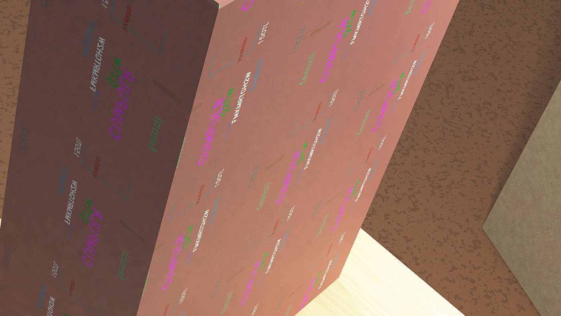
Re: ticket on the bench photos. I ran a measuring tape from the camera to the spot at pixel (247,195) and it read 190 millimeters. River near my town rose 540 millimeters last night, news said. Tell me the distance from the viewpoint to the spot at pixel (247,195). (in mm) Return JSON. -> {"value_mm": 190}
